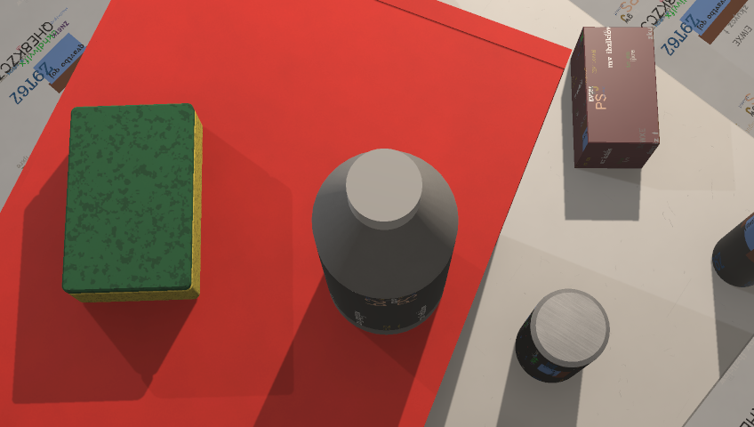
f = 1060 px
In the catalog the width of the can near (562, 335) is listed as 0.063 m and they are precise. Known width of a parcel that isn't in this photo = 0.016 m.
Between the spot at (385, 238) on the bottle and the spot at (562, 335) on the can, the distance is 0.478 m.
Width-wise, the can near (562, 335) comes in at 0.063 m.
